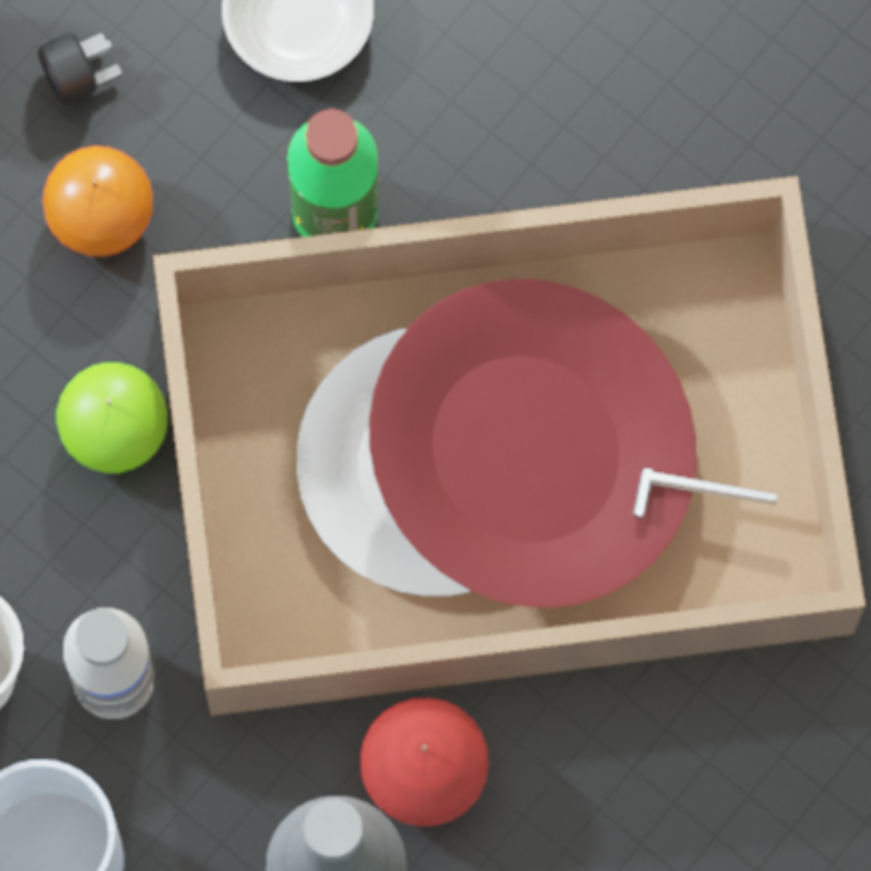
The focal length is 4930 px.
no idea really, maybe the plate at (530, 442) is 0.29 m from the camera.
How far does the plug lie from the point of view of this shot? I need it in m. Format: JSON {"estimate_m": 2.95}
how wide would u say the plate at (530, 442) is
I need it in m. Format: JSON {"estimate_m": 0.2}
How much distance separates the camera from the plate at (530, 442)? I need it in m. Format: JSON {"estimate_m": 2.9}
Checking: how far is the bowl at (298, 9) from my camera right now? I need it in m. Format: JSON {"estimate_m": 3}
